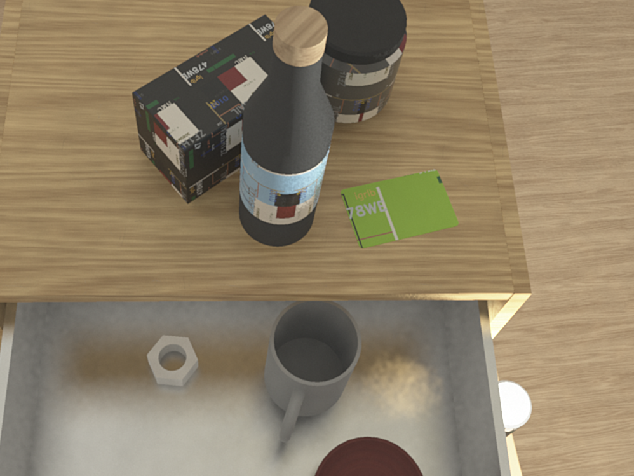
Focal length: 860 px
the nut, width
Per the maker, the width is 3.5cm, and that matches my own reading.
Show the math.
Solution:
Actual span = 3.5 cm (from the question)
Answer: 3.5 cm
